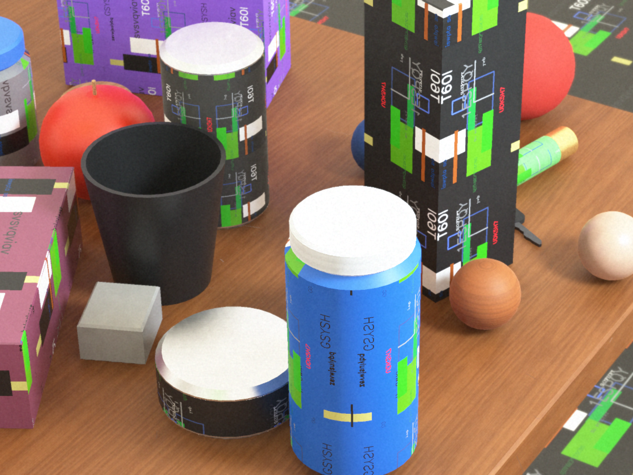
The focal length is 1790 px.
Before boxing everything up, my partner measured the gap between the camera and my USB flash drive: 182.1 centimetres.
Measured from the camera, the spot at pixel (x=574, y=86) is 309.8 centimetres away.
